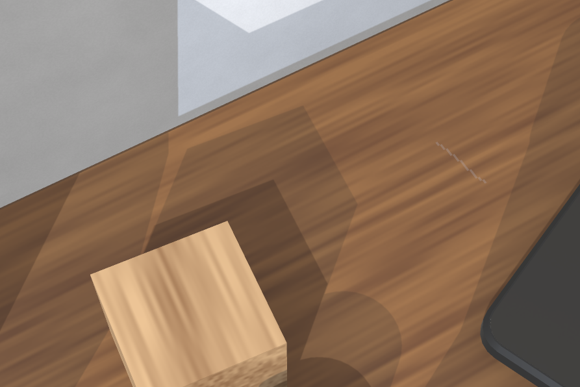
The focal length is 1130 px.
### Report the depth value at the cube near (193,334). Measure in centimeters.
29.7 cm.

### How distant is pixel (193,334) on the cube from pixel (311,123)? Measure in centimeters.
10.7 cm.

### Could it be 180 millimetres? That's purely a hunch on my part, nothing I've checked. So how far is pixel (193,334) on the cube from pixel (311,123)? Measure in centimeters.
10.7 cm.

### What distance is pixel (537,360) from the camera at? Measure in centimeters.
32.7 cm.

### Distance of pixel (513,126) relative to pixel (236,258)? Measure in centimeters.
12.1 cm.

